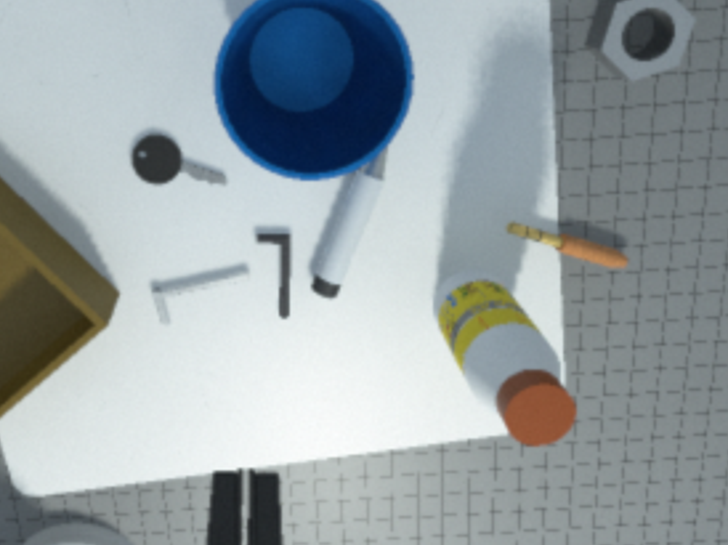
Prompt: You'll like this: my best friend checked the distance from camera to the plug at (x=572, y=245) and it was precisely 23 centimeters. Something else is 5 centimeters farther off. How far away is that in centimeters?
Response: 28 centimeters

